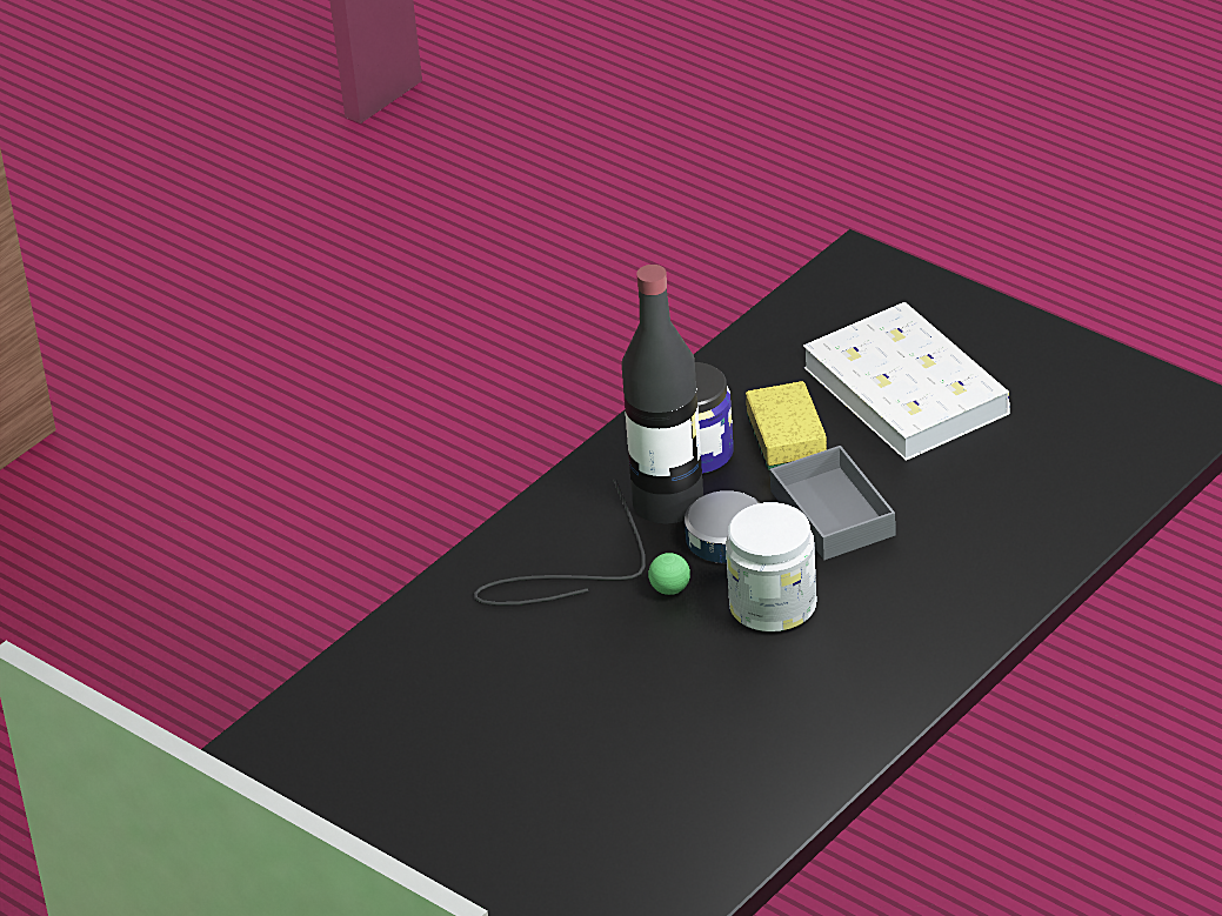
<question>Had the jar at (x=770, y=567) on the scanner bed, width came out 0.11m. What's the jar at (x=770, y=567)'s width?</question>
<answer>0.11m</answer>
